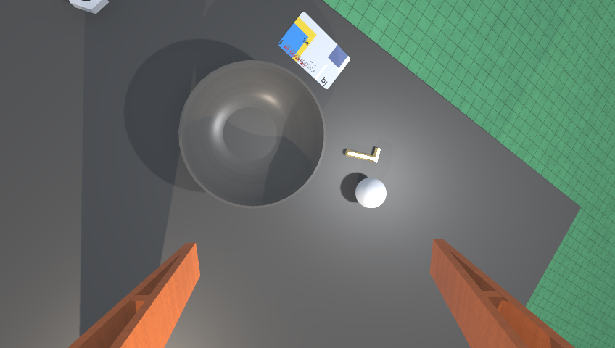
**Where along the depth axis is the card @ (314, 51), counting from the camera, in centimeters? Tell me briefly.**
The z-distance from the camera to the card @ (314, 51) is 43.2cm.

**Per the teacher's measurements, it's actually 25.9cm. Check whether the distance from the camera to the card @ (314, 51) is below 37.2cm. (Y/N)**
Y.

